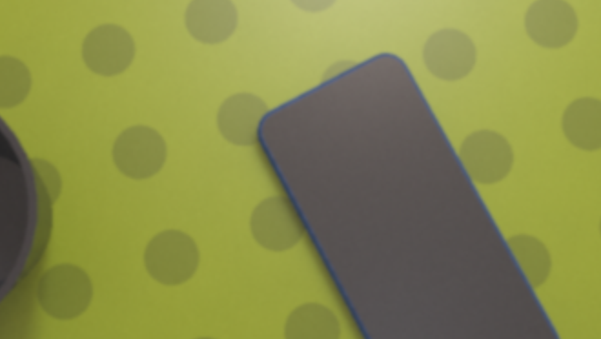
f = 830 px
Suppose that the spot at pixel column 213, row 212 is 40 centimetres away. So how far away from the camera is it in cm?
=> 40
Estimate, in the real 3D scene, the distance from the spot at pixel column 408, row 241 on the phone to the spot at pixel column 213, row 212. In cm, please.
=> 9.4
